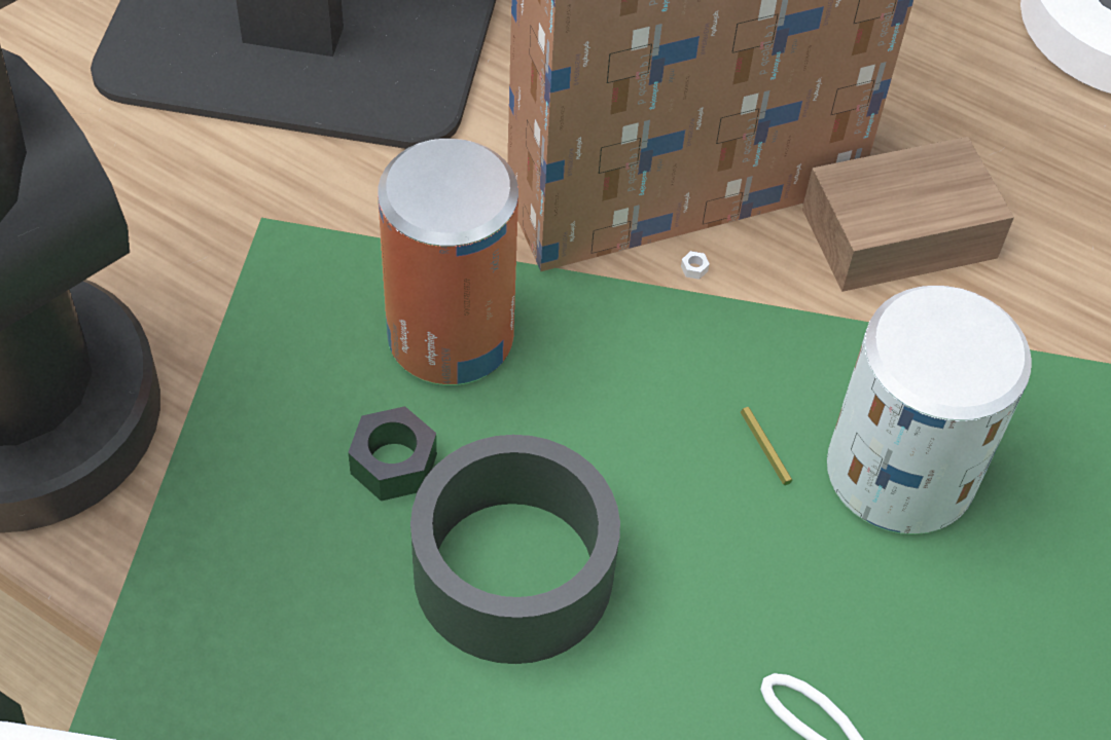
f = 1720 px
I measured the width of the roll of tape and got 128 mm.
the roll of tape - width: 128 mm
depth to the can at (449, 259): 1097 mm
